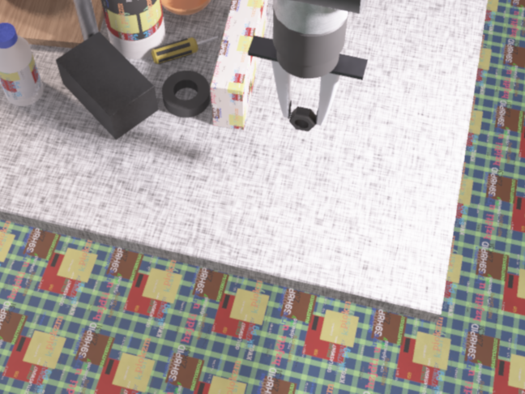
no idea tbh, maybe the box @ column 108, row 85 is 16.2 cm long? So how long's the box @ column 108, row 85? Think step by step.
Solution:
Depth ≈ 117.4 cm
Endpoints: (73, 48), (142, 120)
Size in pixels = √((142 - 73)² + (120 - 48)²) = 100 px
Focal length ≈ 920 px
Real size = depth × size in pixels / focal length = 117.4 × 100 / 920 = 12.8 cm
